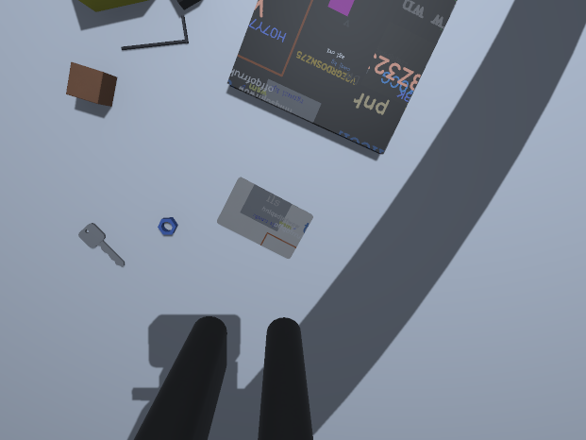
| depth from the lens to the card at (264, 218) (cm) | 36.6 |
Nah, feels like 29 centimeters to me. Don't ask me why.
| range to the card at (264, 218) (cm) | 36.6 |
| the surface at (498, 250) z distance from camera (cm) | 38.1 |
